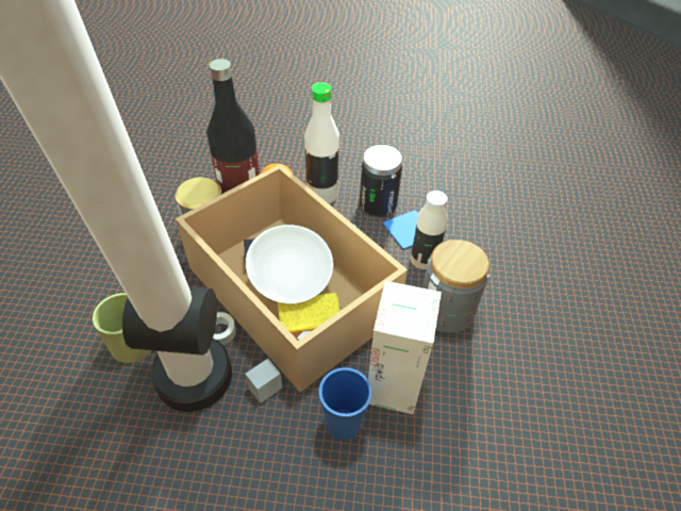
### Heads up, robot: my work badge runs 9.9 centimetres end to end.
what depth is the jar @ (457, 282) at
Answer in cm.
76.6 cm

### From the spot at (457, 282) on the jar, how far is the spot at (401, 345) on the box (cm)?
16.4 cm

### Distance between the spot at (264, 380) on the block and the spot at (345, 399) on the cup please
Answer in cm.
11.4 cm

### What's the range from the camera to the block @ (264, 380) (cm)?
75.4 cm

